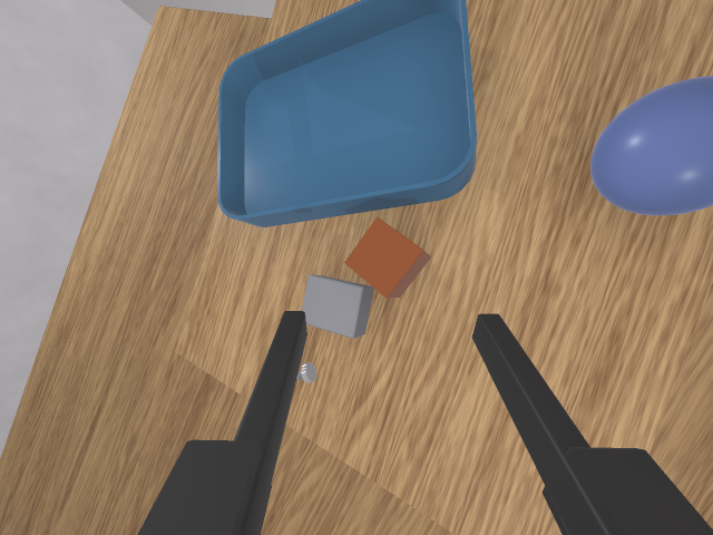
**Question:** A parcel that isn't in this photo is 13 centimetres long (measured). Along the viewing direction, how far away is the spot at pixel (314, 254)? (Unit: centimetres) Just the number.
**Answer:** 22.7

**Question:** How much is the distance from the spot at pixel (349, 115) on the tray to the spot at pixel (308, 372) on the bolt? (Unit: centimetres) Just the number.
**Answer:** 20.1

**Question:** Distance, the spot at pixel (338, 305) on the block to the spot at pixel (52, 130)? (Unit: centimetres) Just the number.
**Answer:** 51.6

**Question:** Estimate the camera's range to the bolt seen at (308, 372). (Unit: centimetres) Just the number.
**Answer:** 20.8

